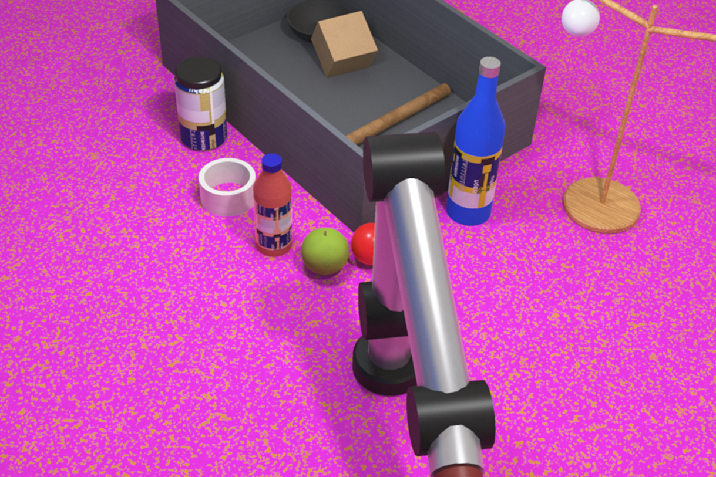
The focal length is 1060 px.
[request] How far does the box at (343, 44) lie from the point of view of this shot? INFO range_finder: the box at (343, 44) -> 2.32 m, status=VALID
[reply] 2.32 m
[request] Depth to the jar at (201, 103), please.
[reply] 2.1 m
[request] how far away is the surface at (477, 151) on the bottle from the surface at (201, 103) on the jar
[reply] 0.57 m
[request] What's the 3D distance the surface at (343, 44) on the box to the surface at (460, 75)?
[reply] 0.26 m
